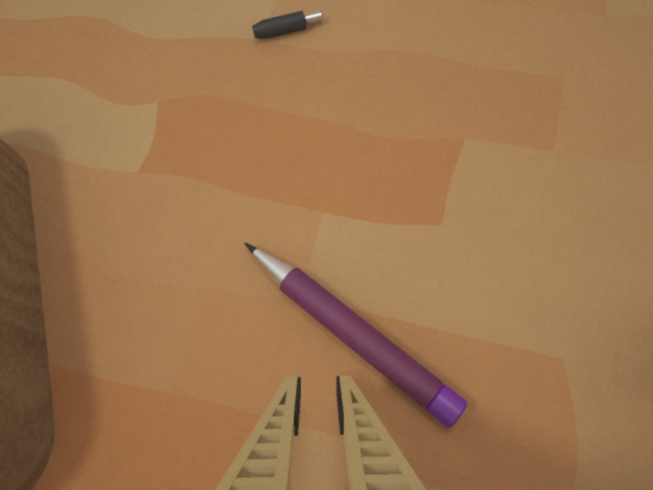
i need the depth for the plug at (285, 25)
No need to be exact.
around 27 cm

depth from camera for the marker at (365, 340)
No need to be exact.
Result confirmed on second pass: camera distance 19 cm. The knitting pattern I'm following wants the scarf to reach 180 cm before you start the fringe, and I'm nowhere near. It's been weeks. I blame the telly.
19 cm

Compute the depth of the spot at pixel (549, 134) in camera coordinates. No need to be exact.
around 24 cm

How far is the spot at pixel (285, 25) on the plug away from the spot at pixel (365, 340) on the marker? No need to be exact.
around 19 cm

